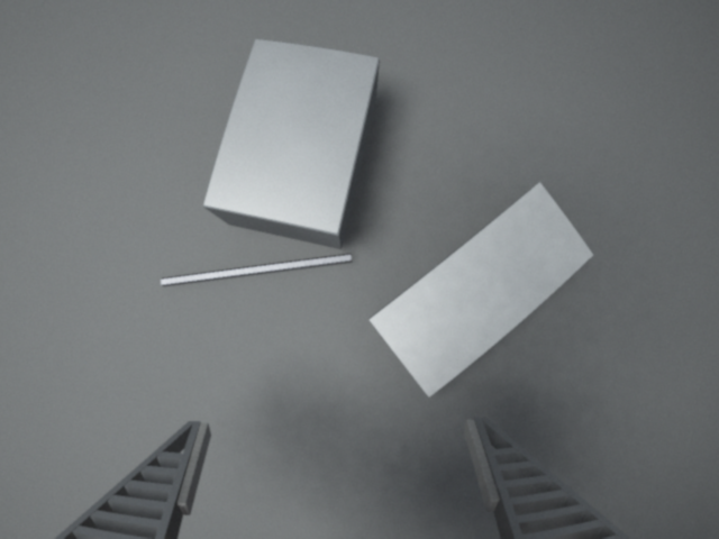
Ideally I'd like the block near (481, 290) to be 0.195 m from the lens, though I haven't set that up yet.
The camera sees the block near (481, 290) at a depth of 0.163 m.
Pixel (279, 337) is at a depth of 0.182 m.
